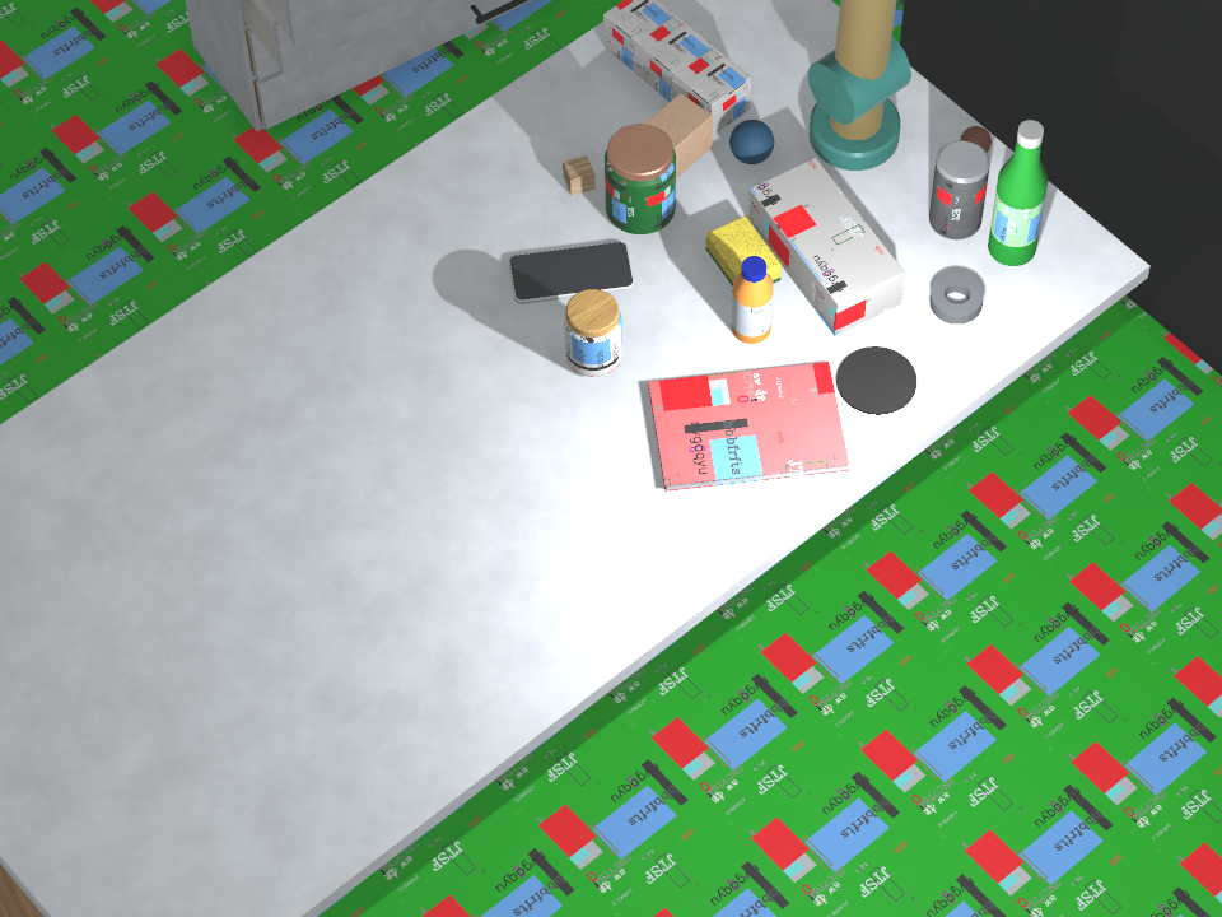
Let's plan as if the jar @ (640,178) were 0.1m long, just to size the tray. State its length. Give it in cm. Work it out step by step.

Distance ≈ 386.6 cm
Edge pixels: (640, 124), (640, 233)
Apparent size = 233 - 124 = 109 px
Focal length ≈ 3120 px
Physical size = distance · apparent size / focal length = 386.6 · 109 / 3120 = 13.5 cm
